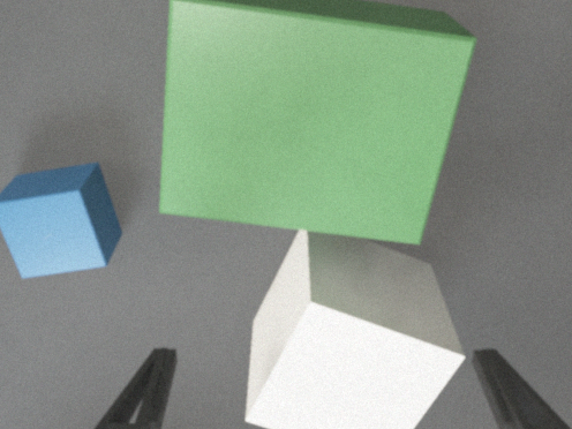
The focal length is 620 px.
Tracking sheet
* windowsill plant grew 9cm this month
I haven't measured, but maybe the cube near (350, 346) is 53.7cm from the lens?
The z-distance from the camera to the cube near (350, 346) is 16cm.
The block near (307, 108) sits 14.1cm from the camera.
